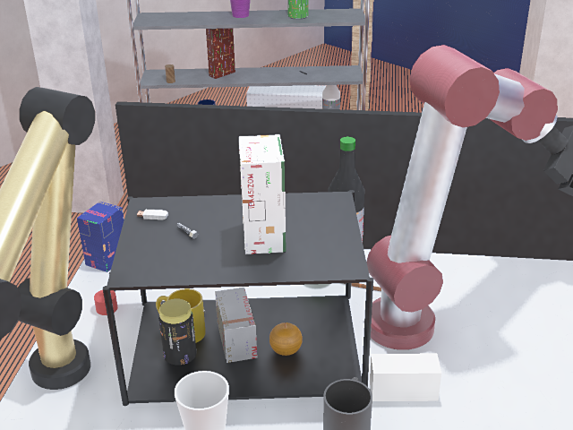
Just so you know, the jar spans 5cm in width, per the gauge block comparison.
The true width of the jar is 5cm.
